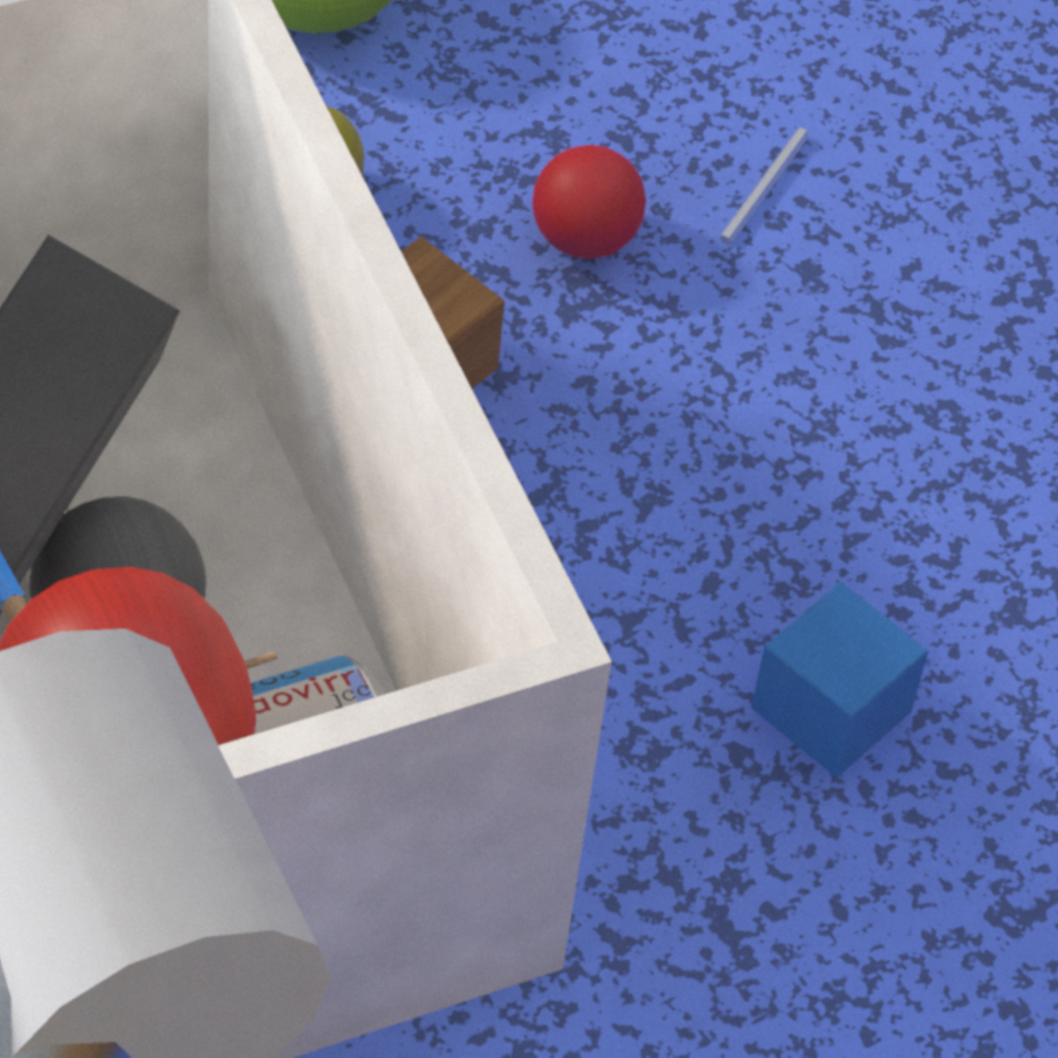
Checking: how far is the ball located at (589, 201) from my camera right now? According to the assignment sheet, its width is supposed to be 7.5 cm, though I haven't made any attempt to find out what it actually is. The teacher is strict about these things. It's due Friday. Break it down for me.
True size ≈ 3.9 cm
Edges: (533, 201), (645, 201)
Apparent size = 645 - 533 = 112 px
Focal length ≈ 3730 px
Depth = focal length * true size / apparent size = 3730 * 3.9 / 112 = 129.9 cm
